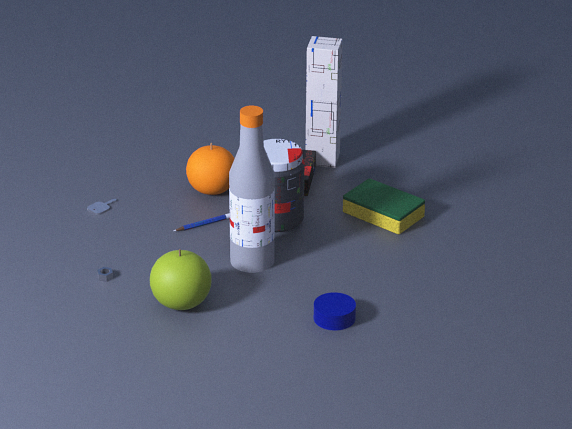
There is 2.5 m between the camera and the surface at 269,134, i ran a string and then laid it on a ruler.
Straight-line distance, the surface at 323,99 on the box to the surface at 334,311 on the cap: 0.4 m.
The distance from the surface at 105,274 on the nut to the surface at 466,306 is 0.45 m.
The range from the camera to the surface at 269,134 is 2.5 m.
